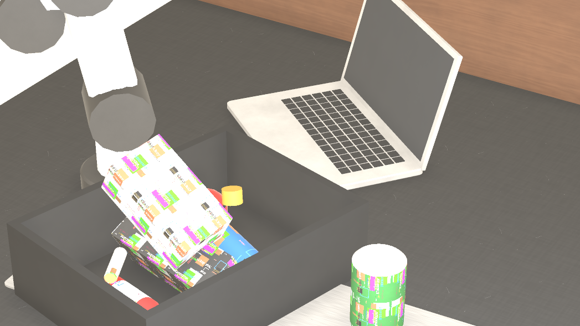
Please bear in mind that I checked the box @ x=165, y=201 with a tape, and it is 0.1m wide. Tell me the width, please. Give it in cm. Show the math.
Physical size ≈ 10.0 cm (from the question)
There's nothing to calculate: the width is 10.0 cm.
